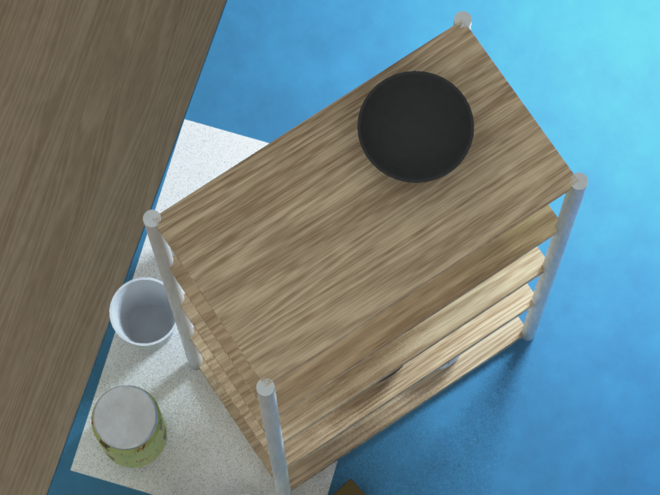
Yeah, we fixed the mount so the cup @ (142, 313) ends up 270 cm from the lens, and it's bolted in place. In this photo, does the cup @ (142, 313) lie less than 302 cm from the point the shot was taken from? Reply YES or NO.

YES

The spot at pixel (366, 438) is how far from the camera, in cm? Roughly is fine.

266

